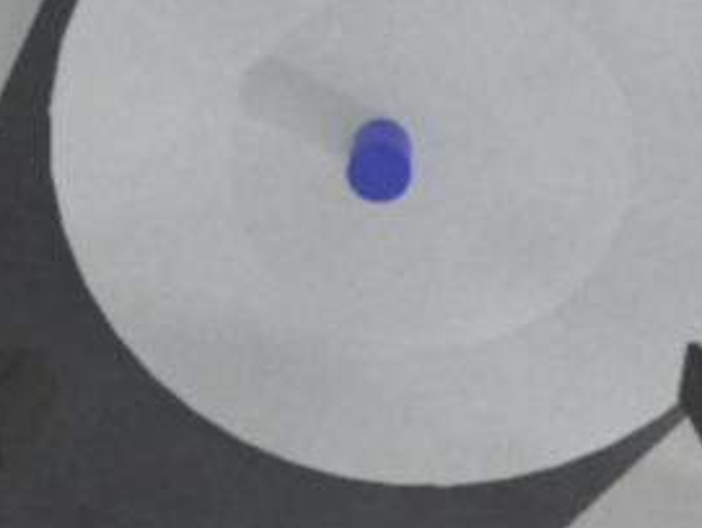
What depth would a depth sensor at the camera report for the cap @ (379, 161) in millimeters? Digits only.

191

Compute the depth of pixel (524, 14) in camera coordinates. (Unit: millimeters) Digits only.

189

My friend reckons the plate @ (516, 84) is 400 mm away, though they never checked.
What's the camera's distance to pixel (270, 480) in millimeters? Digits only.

288

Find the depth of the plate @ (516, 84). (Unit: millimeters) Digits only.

199

